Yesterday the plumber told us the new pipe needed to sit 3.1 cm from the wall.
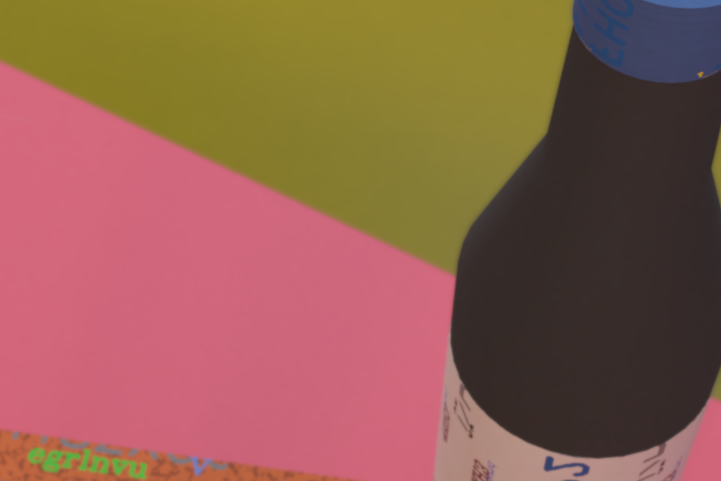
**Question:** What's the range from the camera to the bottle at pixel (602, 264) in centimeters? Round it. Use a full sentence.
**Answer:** The camera sees the bottle at pixel (602, 264) at a depth of 29 cm.

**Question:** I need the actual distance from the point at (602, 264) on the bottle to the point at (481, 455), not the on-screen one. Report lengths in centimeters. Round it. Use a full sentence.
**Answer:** Taking depth into account, the point at (602, 264) on the bottle and the point at (481, 455) are 7 cm apart.

